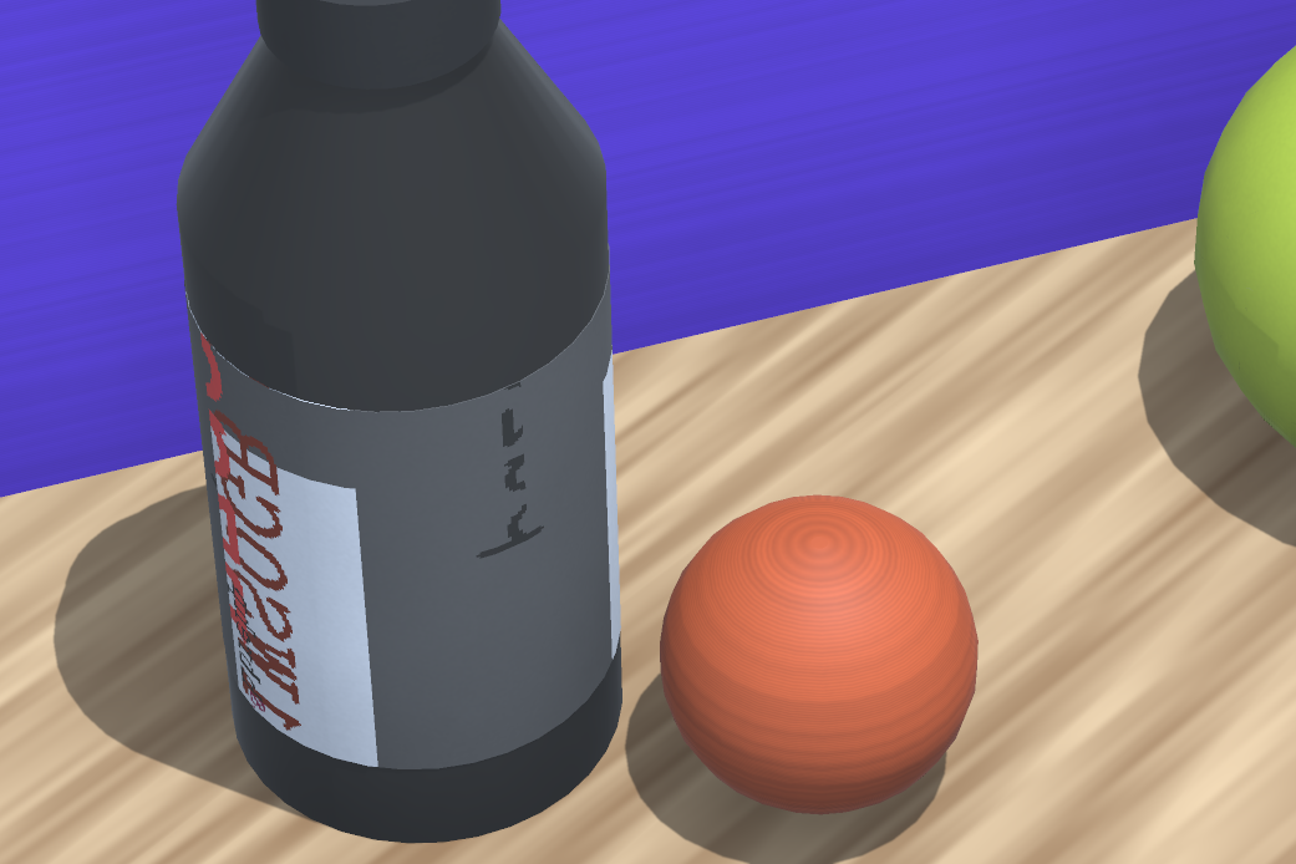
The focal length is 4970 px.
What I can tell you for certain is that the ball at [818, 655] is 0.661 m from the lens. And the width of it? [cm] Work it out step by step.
Distance = 66.1 cm (from the question)
Endpoints: (660, 654), (976, 654)
Apparent span = 976 − 660 = 316 px
True span = distance × apparent span ÷ focal length = 66.1 × 316 ÷ 4970 = 4.2 cm
